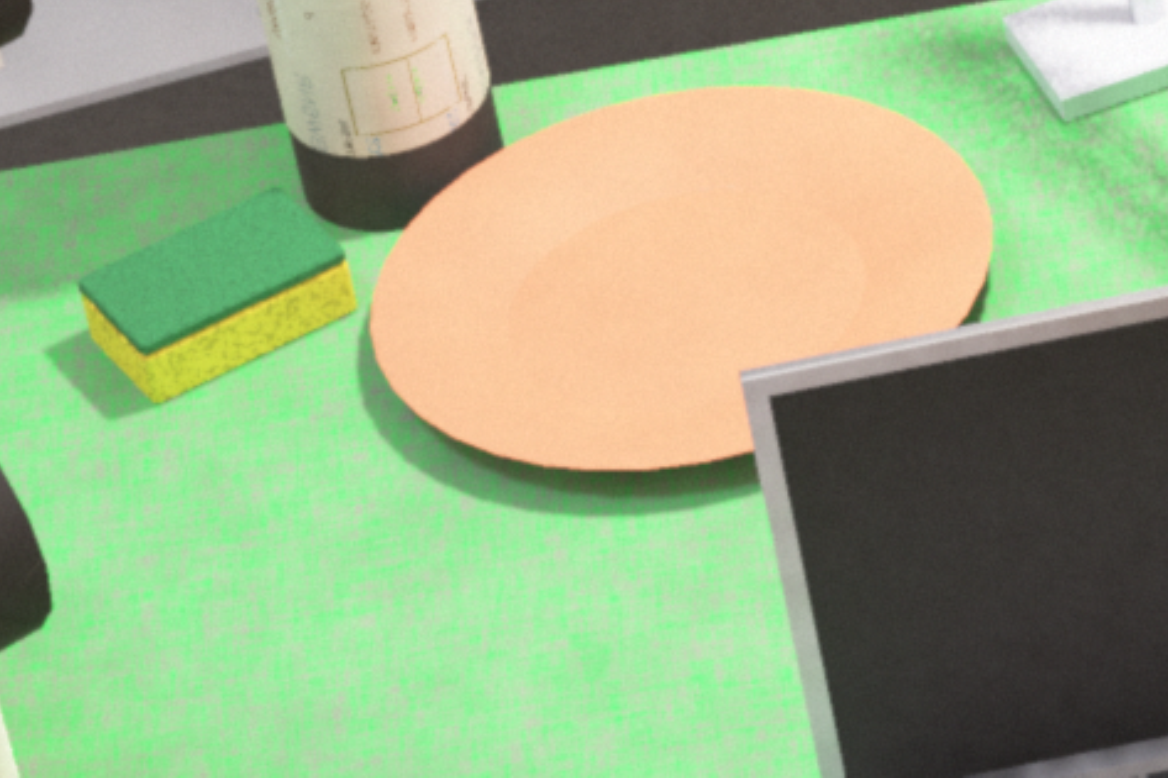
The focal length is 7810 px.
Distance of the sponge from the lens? 10.6ft
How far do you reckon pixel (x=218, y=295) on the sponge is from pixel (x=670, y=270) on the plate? 0.6ft
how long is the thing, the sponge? 0.3ft
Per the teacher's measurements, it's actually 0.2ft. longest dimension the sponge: 0.2ft
